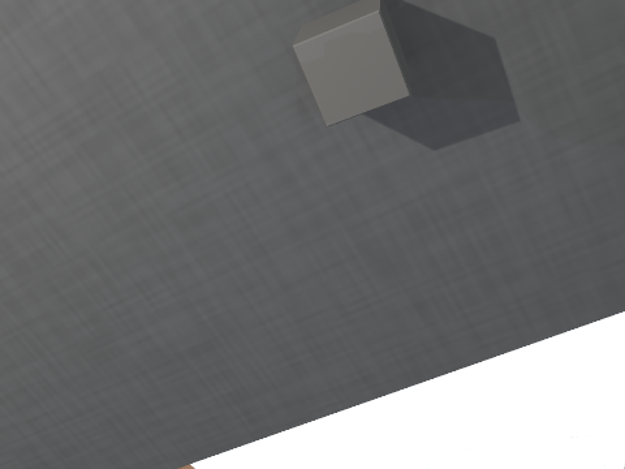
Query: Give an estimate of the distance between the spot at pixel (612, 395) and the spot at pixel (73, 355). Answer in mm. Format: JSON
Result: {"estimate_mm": 291}
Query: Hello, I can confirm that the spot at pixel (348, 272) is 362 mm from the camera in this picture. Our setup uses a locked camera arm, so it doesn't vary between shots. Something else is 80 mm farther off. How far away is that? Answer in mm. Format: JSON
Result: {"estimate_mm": 442}
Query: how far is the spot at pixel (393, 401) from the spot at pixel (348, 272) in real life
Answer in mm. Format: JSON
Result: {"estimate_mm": 85}
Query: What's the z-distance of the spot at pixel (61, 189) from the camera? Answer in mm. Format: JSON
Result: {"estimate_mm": 355}
